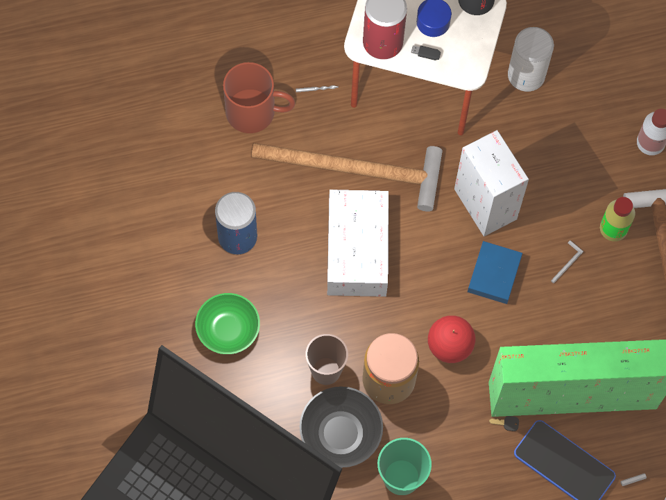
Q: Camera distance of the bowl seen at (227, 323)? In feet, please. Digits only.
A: 9.9
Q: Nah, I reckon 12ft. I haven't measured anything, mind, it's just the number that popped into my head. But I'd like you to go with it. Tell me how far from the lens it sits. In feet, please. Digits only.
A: 9.9
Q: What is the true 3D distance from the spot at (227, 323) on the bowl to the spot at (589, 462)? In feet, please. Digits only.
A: 2.1
